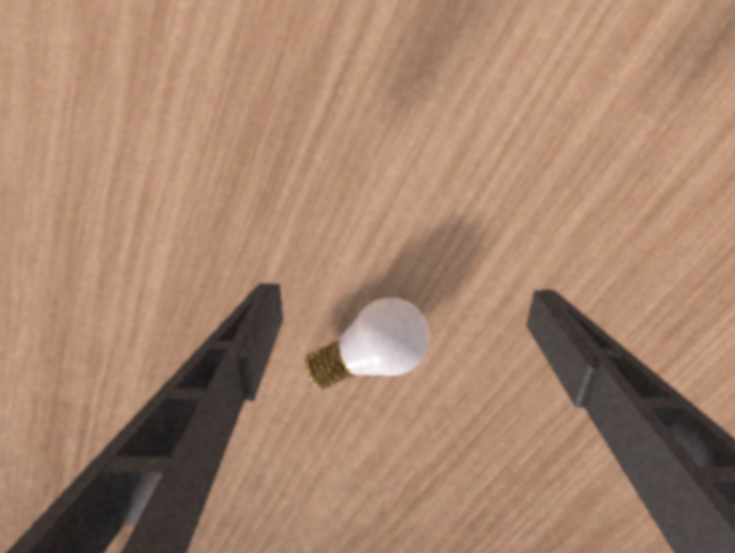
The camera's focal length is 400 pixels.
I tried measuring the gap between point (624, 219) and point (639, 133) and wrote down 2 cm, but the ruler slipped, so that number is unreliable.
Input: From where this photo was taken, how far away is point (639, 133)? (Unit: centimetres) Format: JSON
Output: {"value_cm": 11.9}
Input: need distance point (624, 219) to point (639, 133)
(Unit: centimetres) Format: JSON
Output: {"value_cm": 2.8}
